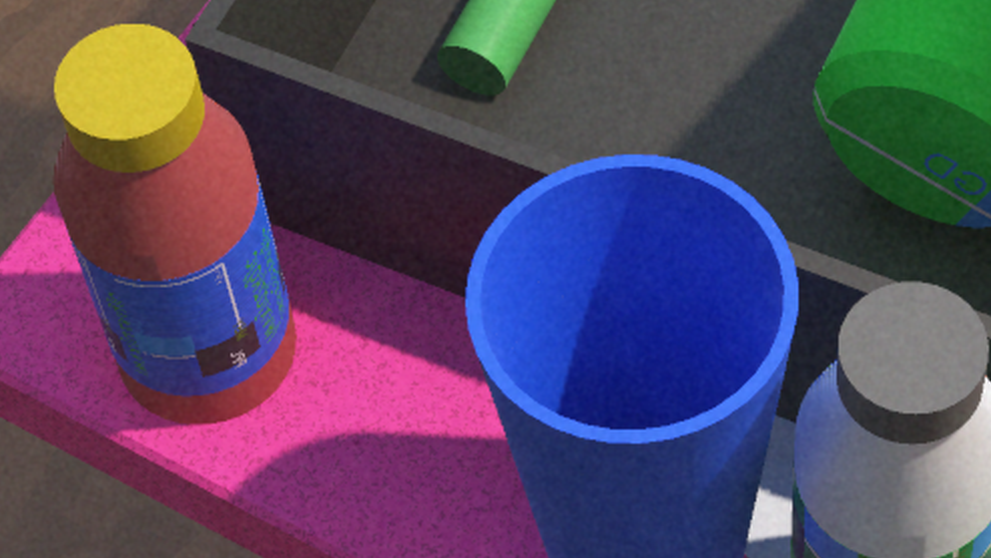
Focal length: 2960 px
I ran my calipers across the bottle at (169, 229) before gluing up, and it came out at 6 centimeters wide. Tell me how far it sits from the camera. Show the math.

Physical span = 6.0 cm (from the question)
Opposite edges: (76, 256), (259, 191)
Span in pixels = √((259 − 76)² + (256 − 191)²) = 194 px
Depth = focal length × physical span ÷ span in pixels = 2960 × 6.0 ÷ 194 = 91.5 cm
